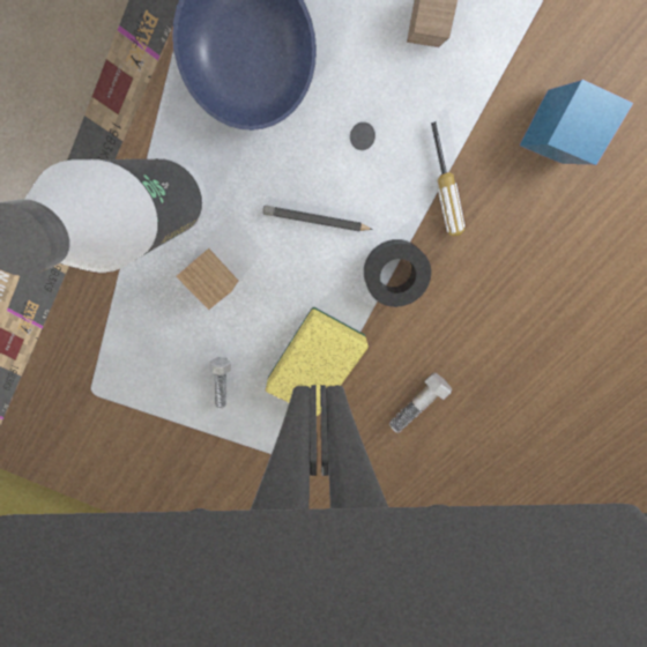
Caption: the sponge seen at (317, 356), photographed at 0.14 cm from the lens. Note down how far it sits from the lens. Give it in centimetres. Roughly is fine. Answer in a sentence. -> 0.14 cm can't be right. It looks like about 35 cm.
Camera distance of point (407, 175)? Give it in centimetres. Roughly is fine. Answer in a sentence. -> I'd say 31 cm.
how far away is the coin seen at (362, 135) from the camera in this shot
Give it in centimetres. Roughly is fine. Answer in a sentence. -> The camera is 30 cm from the coin seen at (362, 135).
